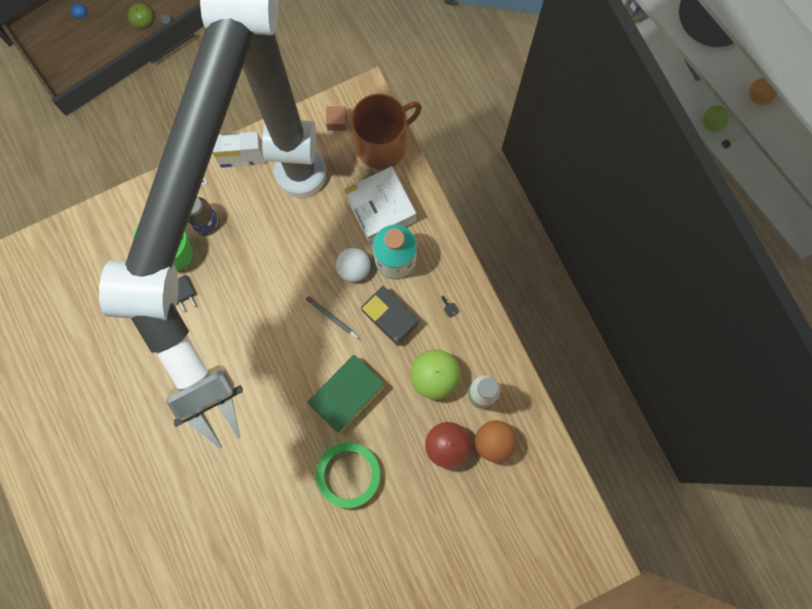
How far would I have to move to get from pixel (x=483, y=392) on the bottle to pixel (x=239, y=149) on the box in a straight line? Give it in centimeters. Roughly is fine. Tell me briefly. It's about 56cm.
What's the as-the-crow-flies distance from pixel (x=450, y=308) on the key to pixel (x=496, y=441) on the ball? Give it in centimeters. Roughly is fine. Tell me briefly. Roughly 24cm in a straight line.
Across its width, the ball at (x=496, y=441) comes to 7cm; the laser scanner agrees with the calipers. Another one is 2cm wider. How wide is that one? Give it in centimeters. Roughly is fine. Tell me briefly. That would be 9cm.
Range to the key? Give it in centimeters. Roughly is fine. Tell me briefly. That's 166cm.
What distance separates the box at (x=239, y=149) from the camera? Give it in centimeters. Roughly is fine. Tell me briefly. That's 163cm.
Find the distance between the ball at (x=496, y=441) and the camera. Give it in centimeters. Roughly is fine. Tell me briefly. 155cm.
